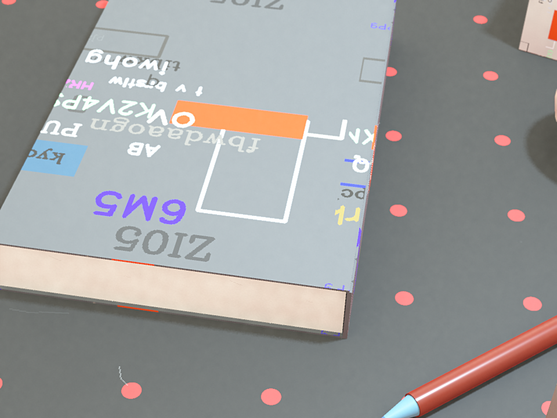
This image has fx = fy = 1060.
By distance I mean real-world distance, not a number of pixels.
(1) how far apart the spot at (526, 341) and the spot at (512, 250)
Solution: approximately 2.6 inches
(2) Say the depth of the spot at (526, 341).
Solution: approximately 17.6 inches
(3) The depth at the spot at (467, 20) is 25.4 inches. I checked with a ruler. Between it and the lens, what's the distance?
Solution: 25.4 inches
